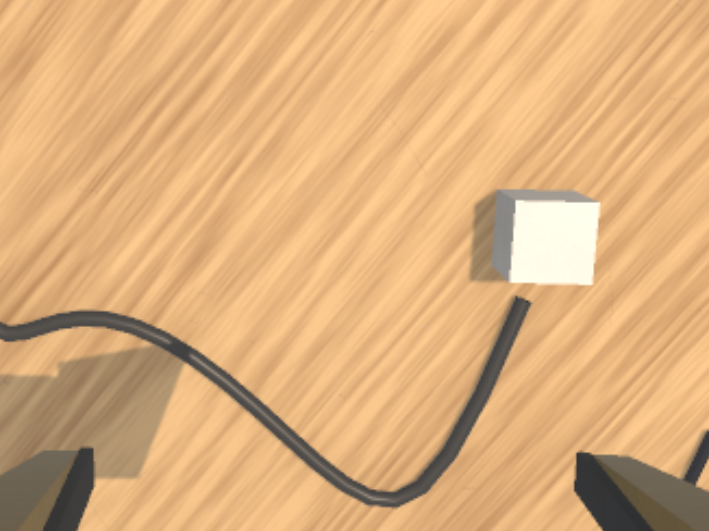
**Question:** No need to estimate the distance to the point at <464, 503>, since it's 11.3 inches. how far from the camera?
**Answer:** 11.3 inches.

